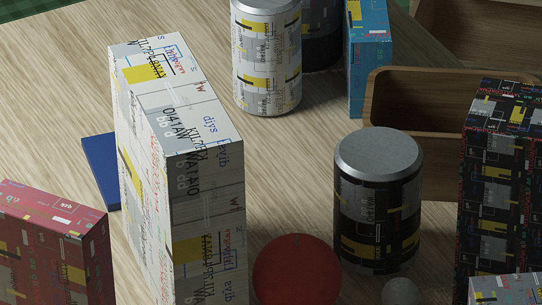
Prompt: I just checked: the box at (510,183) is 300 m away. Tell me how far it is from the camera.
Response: 300 m can't be right. It looks like about 1.39 m.

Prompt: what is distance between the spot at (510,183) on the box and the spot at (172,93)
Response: 0.27 m

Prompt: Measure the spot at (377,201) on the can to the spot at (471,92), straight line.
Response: 0.23 m

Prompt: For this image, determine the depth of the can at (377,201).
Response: 1.48 m

